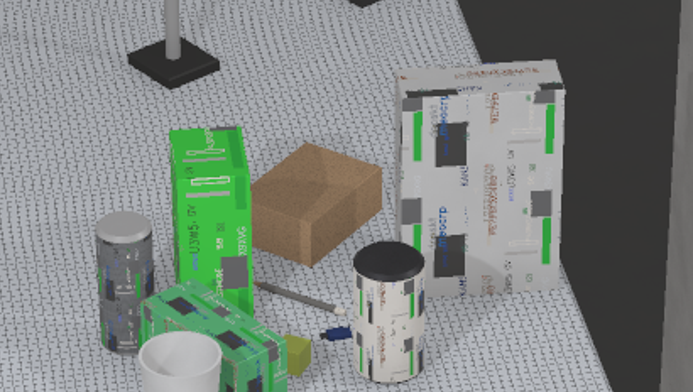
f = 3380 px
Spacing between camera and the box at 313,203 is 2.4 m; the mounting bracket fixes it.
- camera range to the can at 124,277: 2.3 m
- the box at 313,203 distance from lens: 2.4 m
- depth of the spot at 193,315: 2.3 m
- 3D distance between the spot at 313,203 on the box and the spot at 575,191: 1.3 m
